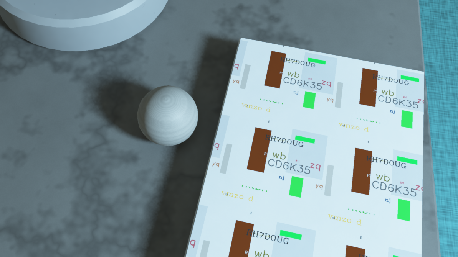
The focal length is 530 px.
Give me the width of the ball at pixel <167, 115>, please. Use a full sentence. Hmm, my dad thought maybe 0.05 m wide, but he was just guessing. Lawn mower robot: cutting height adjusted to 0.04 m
The true width of the ball at pixel <167, 115> is 0.04 m.
